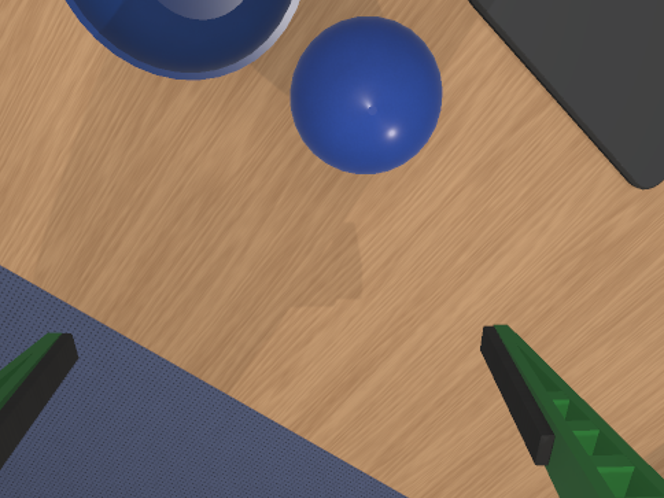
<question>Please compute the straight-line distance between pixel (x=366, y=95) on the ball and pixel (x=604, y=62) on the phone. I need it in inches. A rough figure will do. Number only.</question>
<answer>5</answer>
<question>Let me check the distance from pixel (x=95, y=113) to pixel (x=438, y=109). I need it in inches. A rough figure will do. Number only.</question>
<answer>7</answer>
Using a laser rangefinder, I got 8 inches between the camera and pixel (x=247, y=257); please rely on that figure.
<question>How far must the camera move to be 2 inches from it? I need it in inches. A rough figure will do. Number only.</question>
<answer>6</answer>
